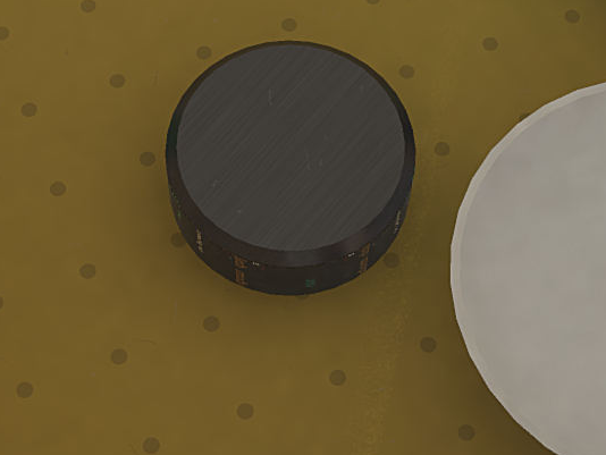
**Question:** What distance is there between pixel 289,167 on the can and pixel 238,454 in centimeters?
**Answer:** 9.7 centimeters

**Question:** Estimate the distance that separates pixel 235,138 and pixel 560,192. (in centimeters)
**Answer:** 11.5 centimeters

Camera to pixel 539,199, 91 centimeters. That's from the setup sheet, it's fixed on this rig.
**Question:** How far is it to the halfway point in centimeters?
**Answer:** 45.5 centimeters

